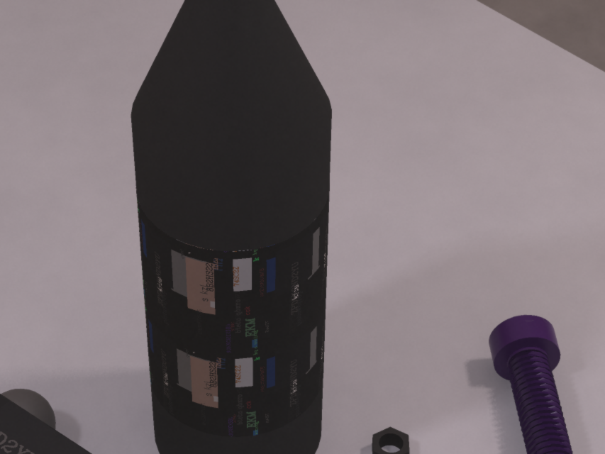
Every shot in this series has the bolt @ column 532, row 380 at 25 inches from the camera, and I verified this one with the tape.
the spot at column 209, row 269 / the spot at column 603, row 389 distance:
7.6 inches
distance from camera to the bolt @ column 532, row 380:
25 inches
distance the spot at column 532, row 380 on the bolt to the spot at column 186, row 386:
5.3 inches
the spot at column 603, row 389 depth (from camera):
25.9 inches
